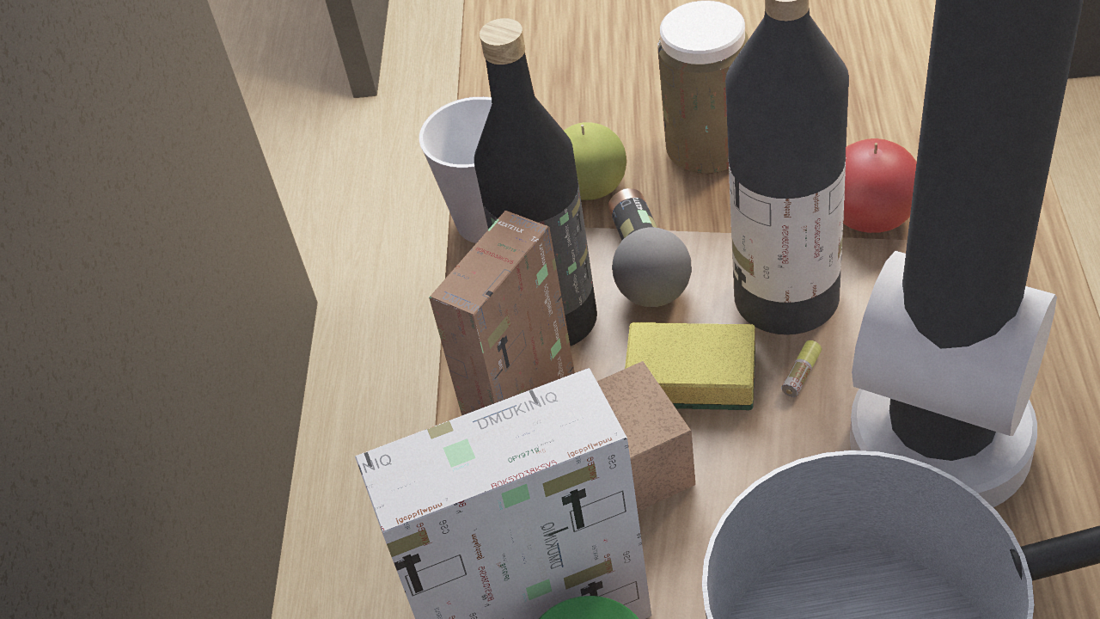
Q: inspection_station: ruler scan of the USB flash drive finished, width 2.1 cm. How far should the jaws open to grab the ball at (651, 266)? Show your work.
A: Depth ≈ 116.8 cm
Edge pixels: (612, 266), (691, 266)
Size in the image = 691 − 612 = 79 px
Focal length ≈ 1420 px
Real size = depth × size in the image / focal length = 116.8 × 79 / 1420 = 6.5 cm
